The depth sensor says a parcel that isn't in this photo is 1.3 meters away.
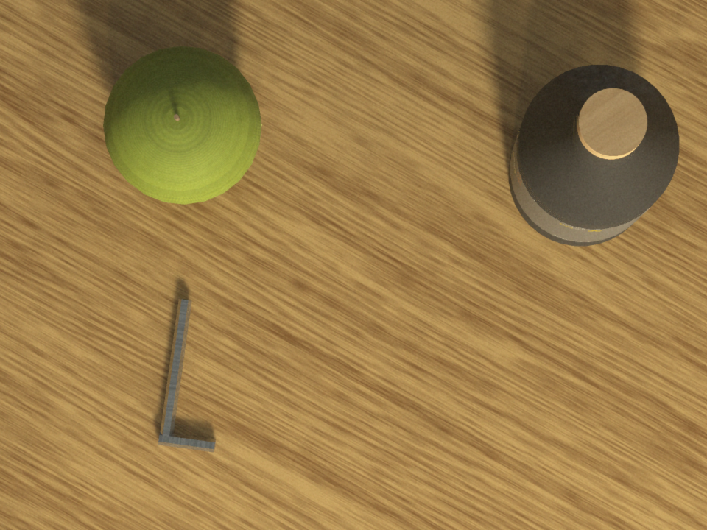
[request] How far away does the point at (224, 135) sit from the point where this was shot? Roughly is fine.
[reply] 1.7 meters.
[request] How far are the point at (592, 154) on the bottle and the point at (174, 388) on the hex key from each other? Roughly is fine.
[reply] 0.4 meters.
